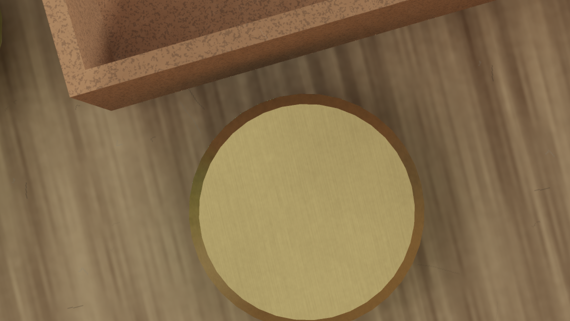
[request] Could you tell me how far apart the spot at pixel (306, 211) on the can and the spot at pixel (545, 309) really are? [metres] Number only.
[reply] 0.108
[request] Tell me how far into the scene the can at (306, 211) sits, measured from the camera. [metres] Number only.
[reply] 0.363
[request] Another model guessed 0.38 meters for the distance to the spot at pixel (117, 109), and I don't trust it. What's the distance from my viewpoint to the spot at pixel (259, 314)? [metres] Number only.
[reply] 0.365
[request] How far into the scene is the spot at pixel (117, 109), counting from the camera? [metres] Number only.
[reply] 0.399
